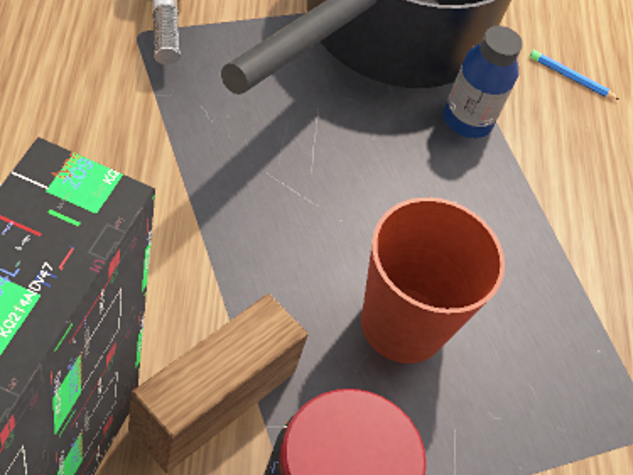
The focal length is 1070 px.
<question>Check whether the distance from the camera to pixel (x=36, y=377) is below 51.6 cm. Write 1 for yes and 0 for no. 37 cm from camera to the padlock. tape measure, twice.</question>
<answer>1</answer>
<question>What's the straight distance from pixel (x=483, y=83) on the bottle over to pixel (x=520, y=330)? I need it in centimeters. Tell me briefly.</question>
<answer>About 19.2 cm apart.</answer>
